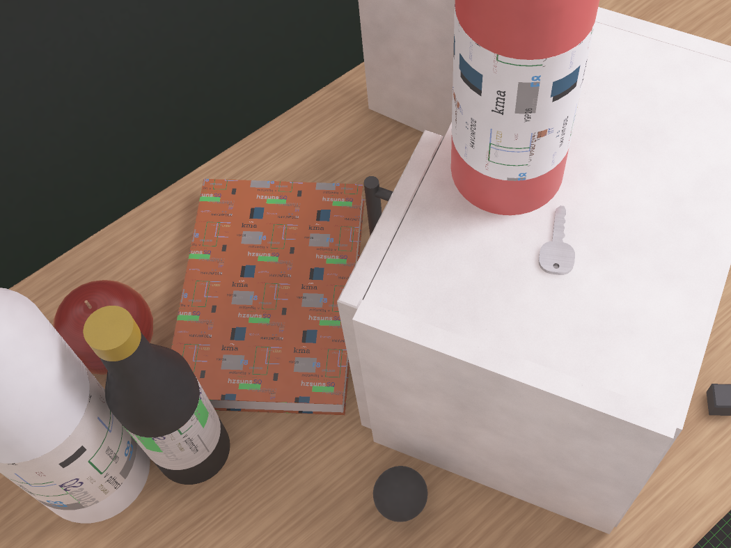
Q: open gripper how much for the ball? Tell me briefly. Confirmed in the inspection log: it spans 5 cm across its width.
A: The span of the ball from edge to edge is 5 cm.
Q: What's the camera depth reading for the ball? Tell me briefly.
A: Measured from the camera, the ball is 88 cm away.
